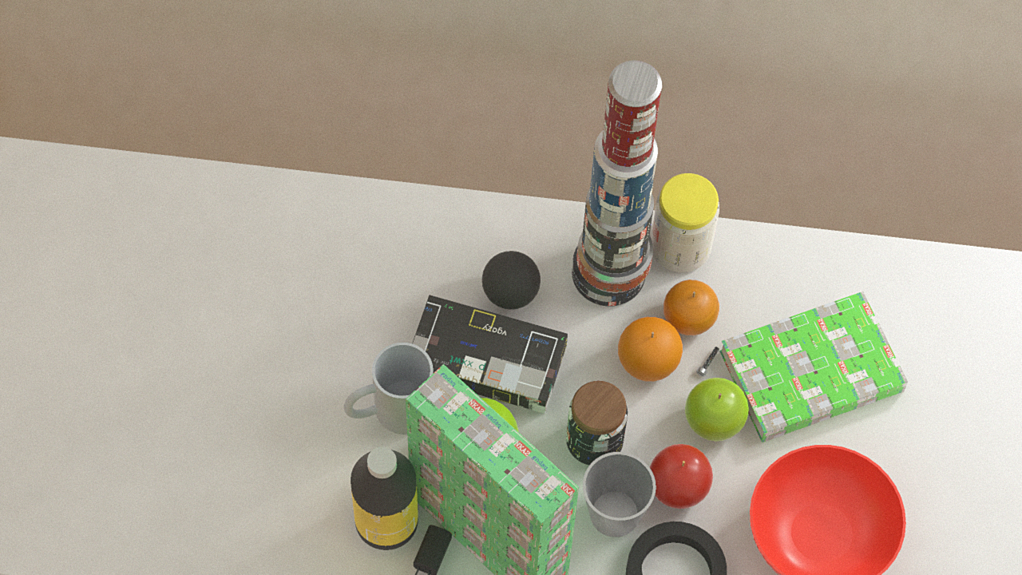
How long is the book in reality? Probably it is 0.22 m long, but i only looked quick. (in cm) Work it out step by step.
Distance from the camera ~ 276.9 cm
Endpoints: (743, 391), (886, 339)
Apparent size = sqrt((886 - 743)**2 + (391 - 339)**2) = 152 px
Focal length ~ 2470 px
Physical size = distance from the camera * apparent size / focal length = 276.9 * 152 / 2470 = 17.0 cm
